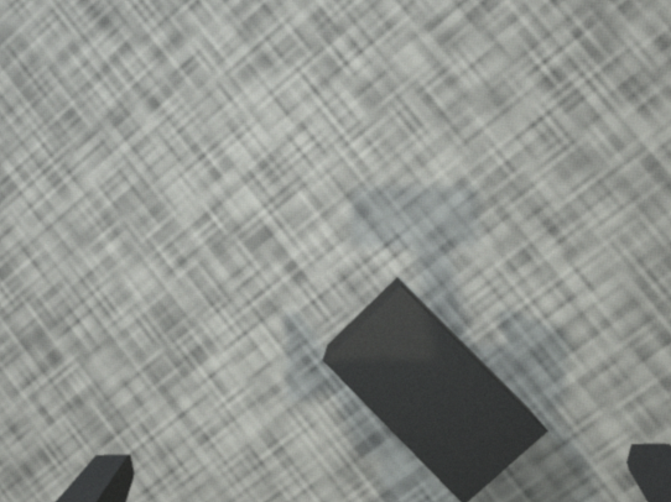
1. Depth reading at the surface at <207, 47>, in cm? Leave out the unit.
23.4
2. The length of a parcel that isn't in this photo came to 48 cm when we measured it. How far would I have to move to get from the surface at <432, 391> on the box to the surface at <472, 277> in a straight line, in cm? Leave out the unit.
5.9
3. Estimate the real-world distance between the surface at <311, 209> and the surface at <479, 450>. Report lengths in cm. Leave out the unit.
13.2
